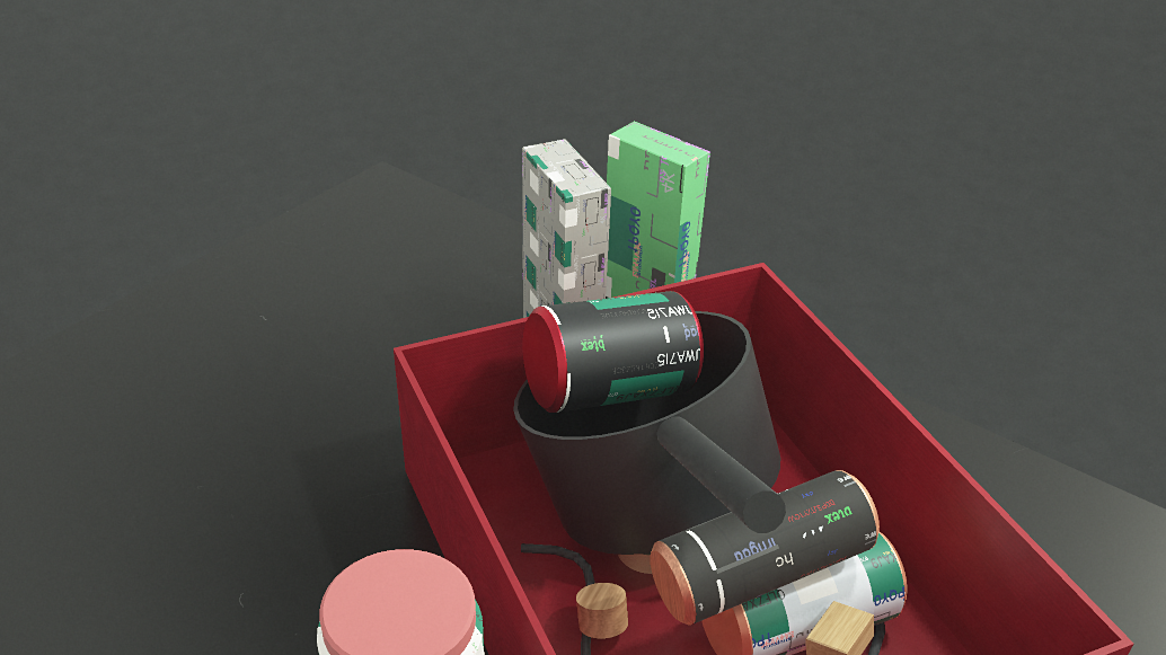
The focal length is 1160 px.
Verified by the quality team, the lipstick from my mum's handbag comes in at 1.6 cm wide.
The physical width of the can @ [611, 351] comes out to 7 cm.
